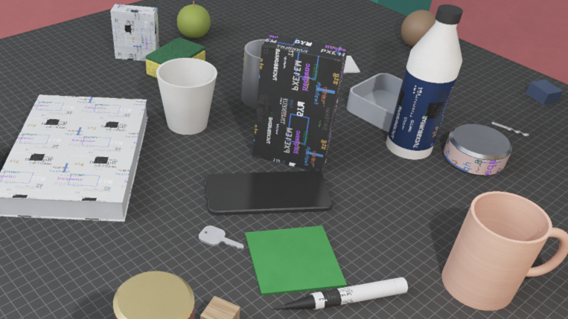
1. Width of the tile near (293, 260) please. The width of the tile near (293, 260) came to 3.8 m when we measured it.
I think there's been a mix-up: it looks like 3.8 inches, not 3.8 m.
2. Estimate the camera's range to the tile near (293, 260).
26.4 inches
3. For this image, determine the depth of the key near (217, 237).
27.4 inches
